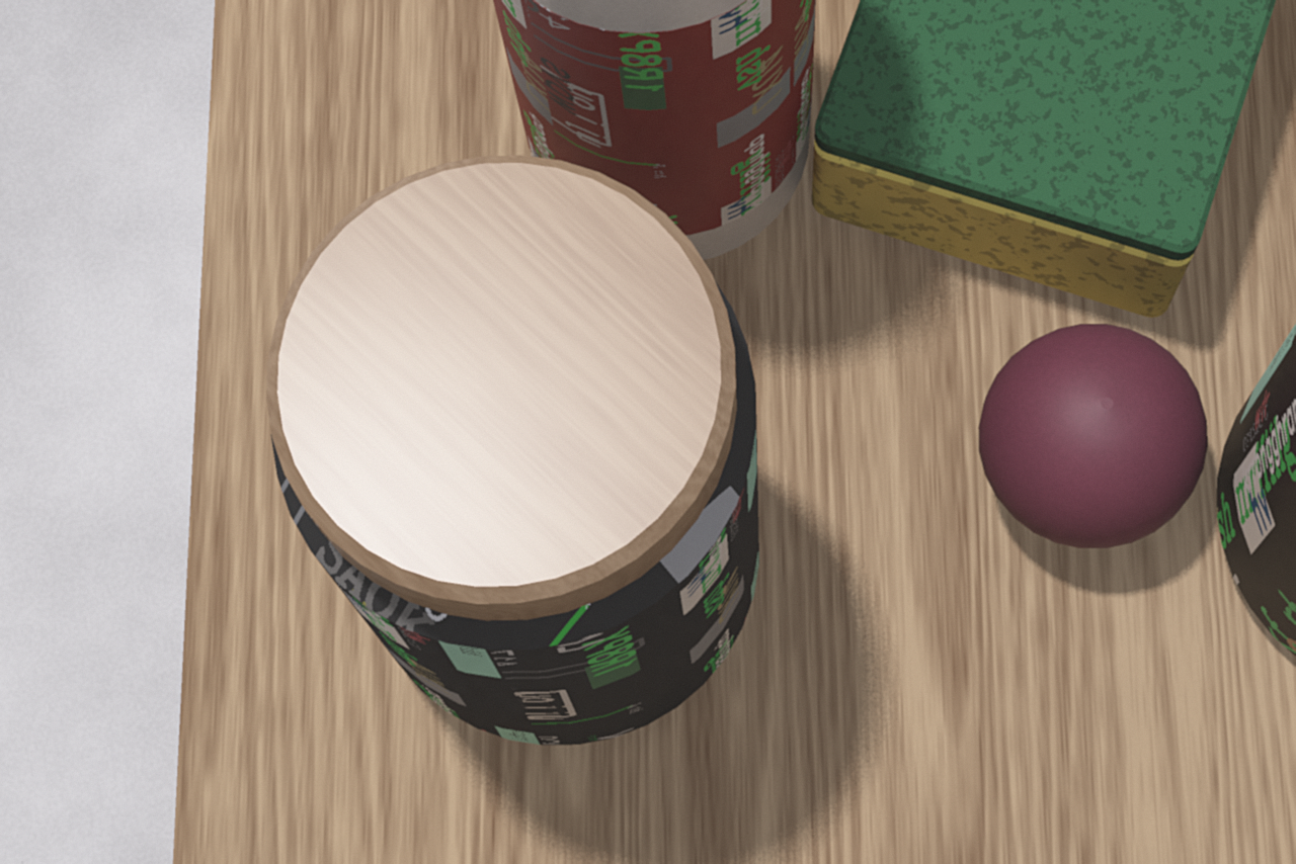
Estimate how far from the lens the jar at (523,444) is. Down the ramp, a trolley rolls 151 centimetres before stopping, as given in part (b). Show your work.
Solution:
True size ~ 7.0 cm
Opposite edges: (275, 456), (757, 444)
Size in pixels = sqrt((757 - 275)**2 + (456 - 444)**2) = 482 px
Focal length ~ 2440 px
Depth = focal length * true size / size in pixels = 2440 * 7.0 / 482 = 35.4 cm
